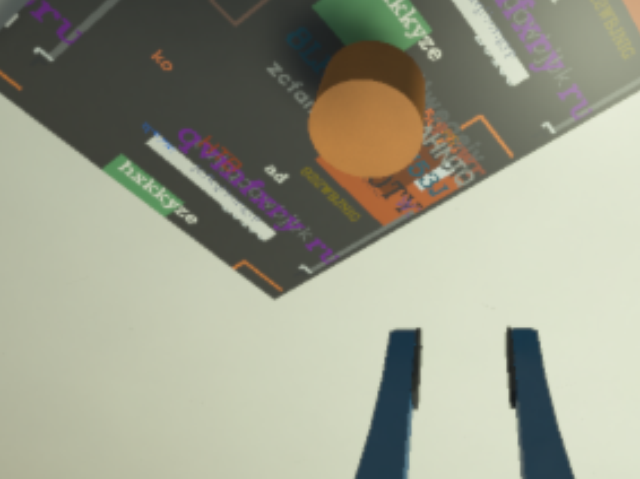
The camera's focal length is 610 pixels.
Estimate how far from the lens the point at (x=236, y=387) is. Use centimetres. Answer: 40.1 centimetres
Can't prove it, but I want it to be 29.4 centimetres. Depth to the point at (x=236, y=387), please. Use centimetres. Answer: 40.1 centimetres
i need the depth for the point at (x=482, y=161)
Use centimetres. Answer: 24.4 centimetres
